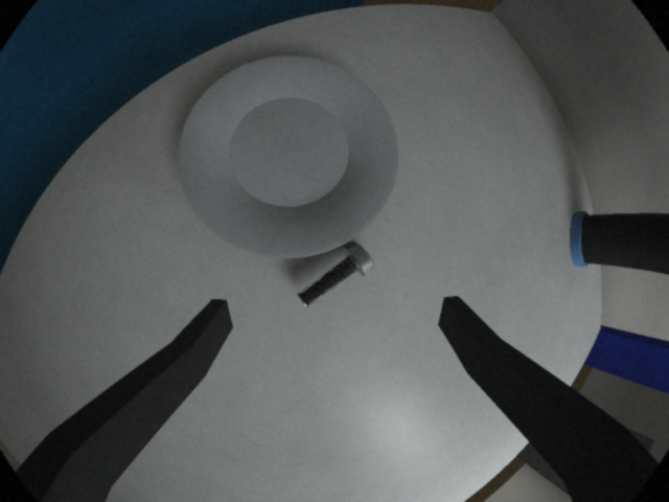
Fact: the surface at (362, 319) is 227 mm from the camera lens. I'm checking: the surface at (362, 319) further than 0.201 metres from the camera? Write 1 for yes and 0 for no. 1
